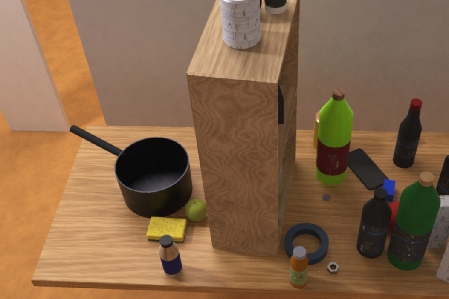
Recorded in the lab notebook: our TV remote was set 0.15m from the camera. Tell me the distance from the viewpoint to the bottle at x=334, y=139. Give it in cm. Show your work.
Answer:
Real size ≈ 8.5 cm
Edges: (318, 134), (350, 137)
Size in the image = sqrt((350 - 318)^2 + (137 - 134)^2) = 32 px
Focal length ≈ 590 px
Distance = focal length * real size / size in the image = 590 * 8.5 / 32 = 156.7 cm
